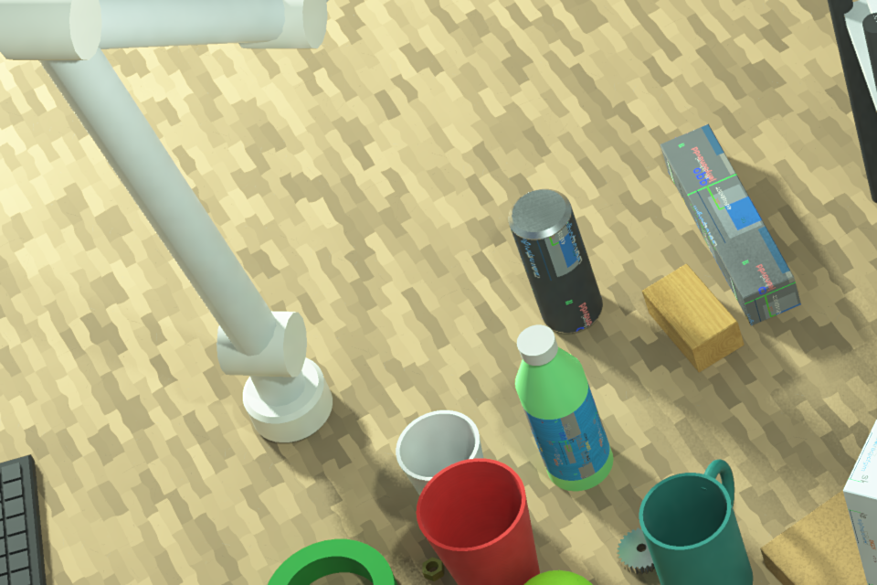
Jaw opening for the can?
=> 0.05 m
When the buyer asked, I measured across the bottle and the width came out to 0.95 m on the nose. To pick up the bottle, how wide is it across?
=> Roughly 0.05 m. The 0.95 m figure must have the wrong number or unit.
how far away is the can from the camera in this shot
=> 2.72 m
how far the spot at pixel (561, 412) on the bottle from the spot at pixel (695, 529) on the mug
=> 0.14 m
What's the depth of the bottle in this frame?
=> 2.62 m
